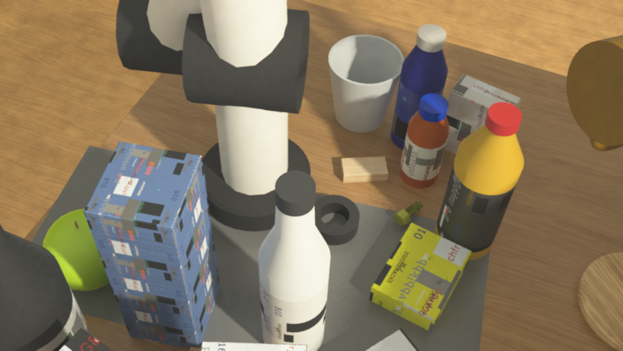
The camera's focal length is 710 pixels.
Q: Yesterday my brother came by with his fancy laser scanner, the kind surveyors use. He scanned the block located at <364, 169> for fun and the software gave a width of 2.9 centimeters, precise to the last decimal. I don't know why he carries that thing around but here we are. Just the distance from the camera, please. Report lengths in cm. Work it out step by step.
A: Physical size = 2.9 cm (given)
Endpoints: (363, 157), (365, 181)
Apparent size = sqrt((365 - 363)^2 + (181 - 157)^2) = 24 px
Distance from the camera = focal length * physical size / apparent size = 710 * 2.9 / 24 = 85.8 cm
